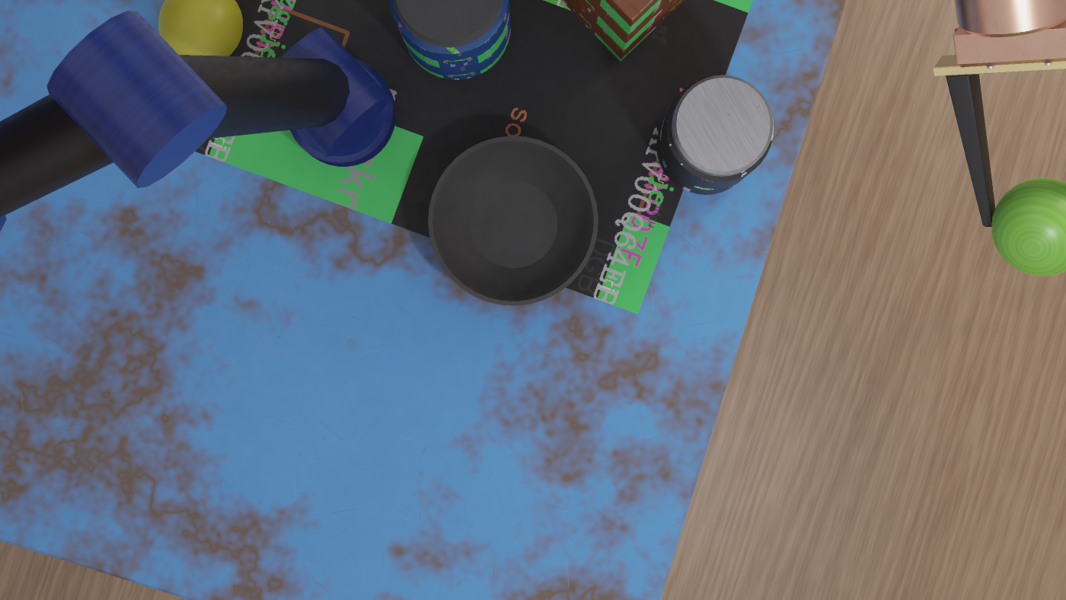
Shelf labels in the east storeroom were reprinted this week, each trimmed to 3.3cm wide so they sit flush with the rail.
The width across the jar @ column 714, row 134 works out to 6.6cm.
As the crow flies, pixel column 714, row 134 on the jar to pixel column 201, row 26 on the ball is 35.1cm.
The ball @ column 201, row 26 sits 124cm from the camera.
